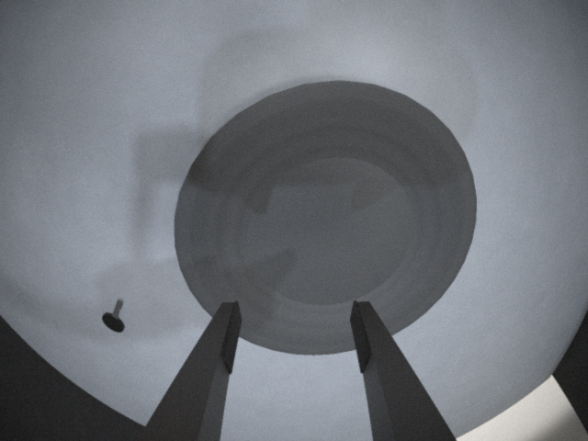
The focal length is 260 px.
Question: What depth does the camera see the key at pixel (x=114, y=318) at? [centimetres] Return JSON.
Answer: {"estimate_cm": 20.6}

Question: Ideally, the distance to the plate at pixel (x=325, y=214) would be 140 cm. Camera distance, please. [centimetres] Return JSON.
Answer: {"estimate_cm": 16.7}

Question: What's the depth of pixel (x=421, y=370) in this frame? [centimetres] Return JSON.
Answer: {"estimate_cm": 28.4}

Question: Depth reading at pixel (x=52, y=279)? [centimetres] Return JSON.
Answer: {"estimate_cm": 18.8}

